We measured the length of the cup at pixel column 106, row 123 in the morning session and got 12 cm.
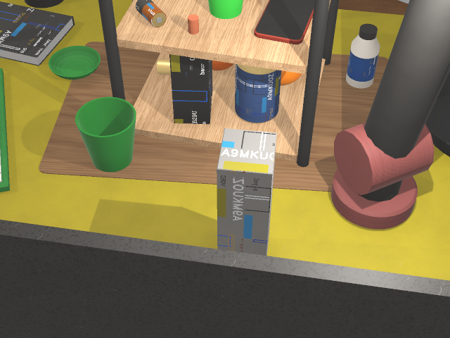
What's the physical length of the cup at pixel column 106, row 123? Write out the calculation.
True span ≈ 12.0 cm (your figure)
So the length is 12.0 cm.
